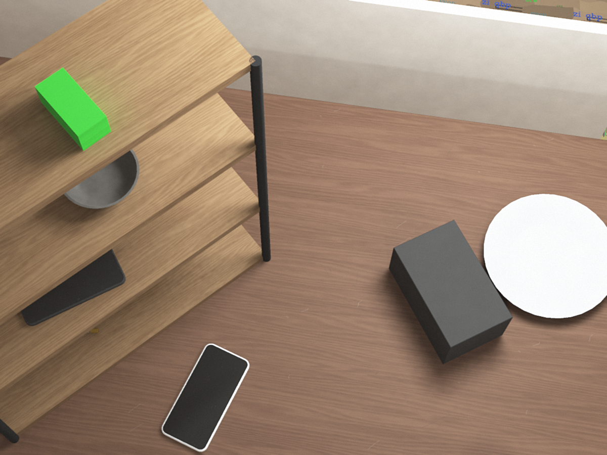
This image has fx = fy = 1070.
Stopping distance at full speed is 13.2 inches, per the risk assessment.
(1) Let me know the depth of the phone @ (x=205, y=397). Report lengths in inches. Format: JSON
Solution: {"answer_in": 65.4}
